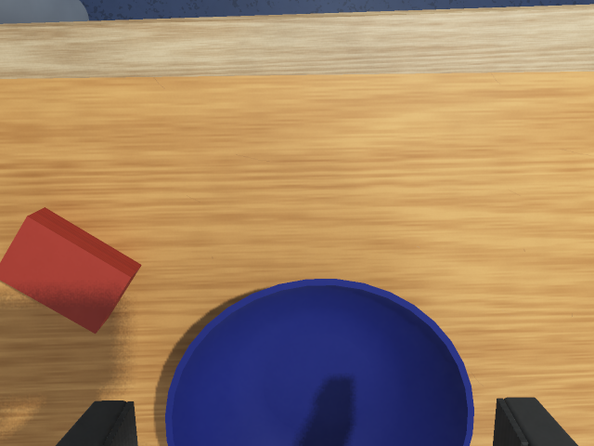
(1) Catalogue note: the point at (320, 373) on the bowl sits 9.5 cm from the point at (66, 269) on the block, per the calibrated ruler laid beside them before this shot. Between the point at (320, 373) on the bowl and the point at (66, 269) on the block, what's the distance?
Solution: 9.5 cm
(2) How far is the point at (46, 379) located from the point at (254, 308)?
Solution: Approximately 8.6 cm
